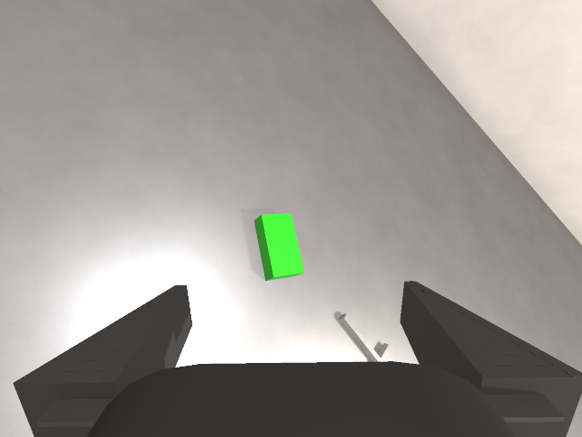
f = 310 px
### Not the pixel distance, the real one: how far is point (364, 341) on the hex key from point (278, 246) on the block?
Around 12 cm.

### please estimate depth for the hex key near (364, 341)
Maybe 28.5 cm.

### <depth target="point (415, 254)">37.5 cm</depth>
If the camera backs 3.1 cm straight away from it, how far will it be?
That would be 40.6 cm.

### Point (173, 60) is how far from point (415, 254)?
I get 33.9 cm.

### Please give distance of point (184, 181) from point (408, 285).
Straight line: 21.3 cm.

